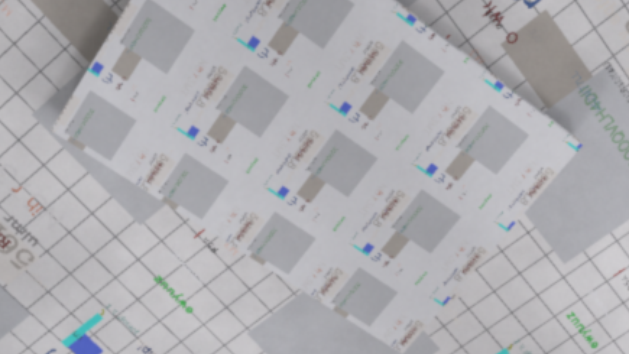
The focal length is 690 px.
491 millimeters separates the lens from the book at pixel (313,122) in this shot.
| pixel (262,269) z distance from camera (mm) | 555 |
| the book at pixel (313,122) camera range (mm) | 491 |
